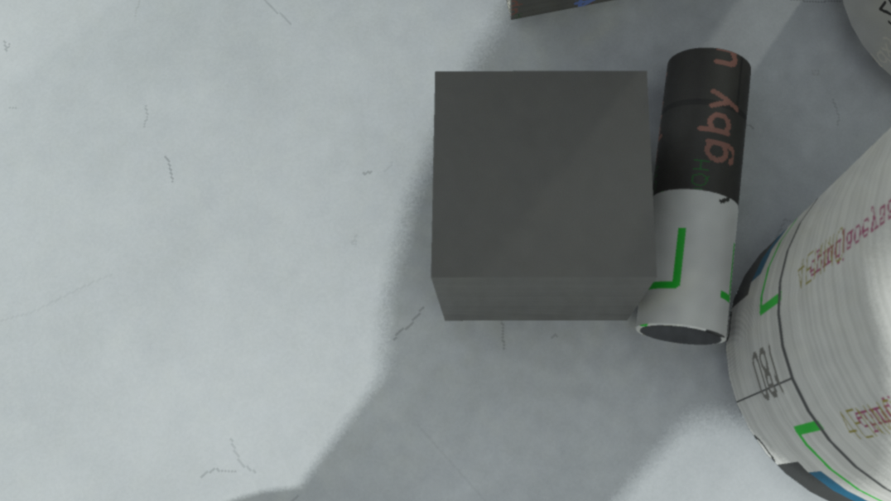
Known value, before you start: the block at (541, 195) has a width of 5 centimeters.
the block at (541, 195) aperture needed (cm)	5
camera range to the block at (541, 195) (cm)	21
